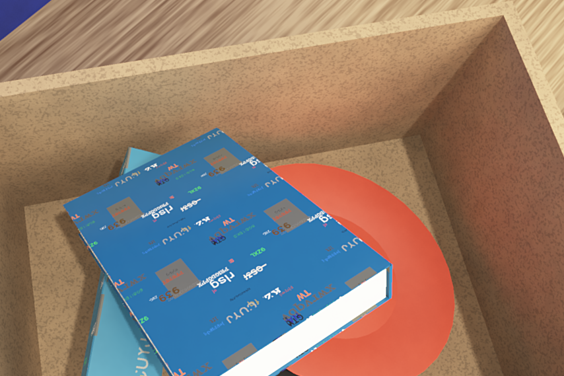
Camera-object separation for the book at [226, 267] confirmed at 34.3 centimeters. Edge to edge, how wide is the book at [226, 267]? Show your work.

Depth ≈ 34.3 cm (given)
Edge pixels: (130, 316), (310, 200)
Span in the image = √((310 − 130)² + (316 − 200)²) = 214 px
Focal length ≈ 560 px
True span = depth × span in the image / focal length = 34.3 × 214 / 560 = 13.1 cm
